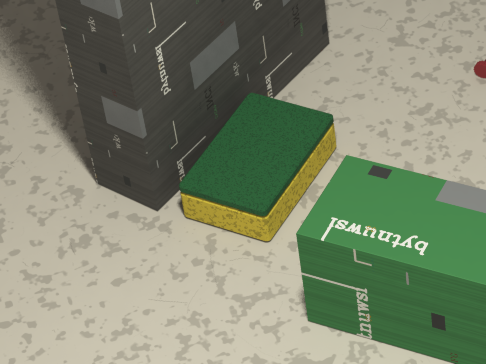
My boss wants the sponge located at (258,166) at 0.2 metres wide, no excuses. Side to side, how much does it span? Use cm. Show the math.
Depth ≈ 129.4 cm
Edges: (216, 135), (301, 195)
Apparent size = √((301 − 216)² + (195 − 135)²) = 104 px
Focal length ≈ 1990 px
True size = depth × apparent size / focal length = 129.4 × 104 / 1990 = 6.8 cm
